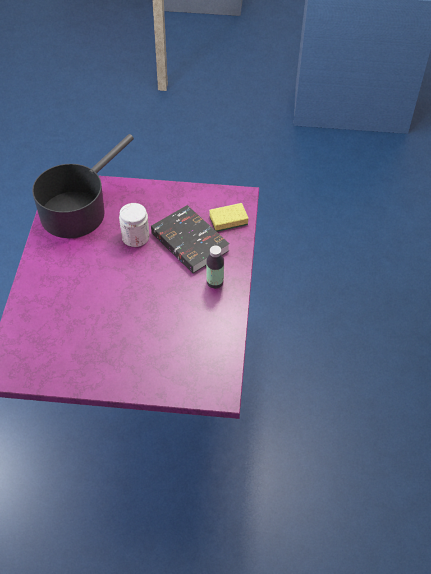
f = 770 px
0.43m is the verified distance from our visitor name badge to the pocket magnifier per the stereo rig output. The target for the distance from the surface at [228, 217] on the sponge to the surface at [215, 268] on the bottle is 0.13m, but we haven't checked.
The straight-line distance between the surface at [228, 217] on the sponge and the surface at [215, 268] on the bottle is 0.25m.
